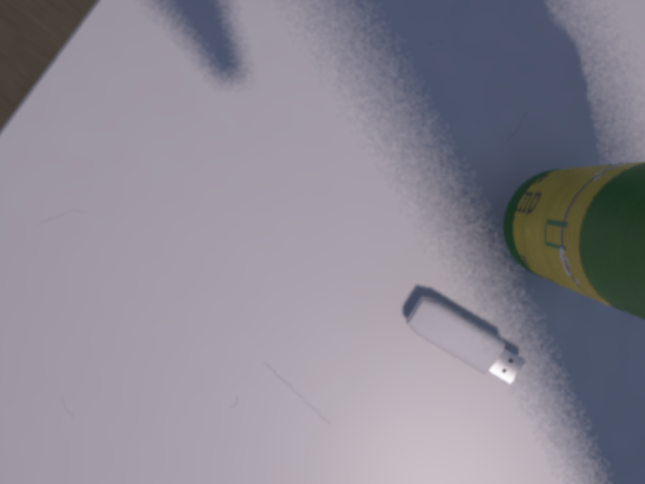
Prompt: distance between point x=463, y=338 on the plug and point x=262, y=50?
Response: Estimated: 14.5 centimeters.

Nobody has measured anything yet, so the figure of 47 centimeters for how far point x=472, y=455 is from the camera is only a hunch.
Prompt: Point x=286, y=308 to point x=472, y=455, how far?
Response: 10.7 centimeters or so.

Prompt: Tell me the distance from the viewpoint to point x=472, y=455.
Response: Close to 27.6 centimeters.

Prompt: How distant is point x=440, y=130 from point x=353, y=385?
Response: About 11.6 centimeters, straight-line.

